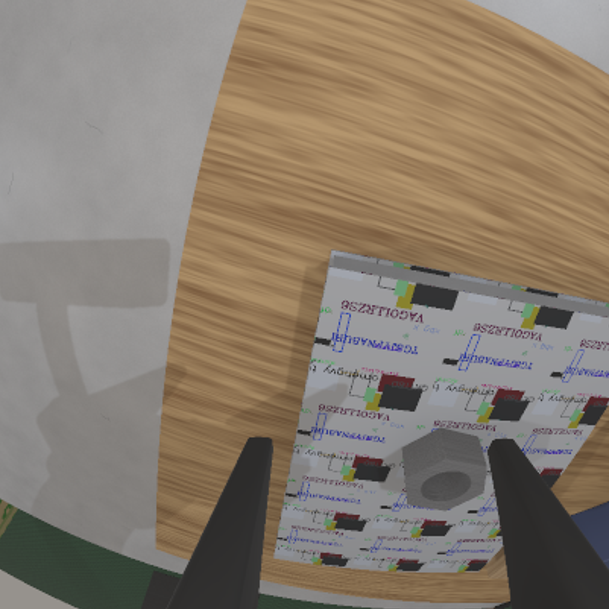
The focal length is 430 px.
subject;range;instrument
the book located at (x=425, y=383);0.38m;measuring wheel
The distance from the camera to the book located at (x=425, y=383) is 0.38m.
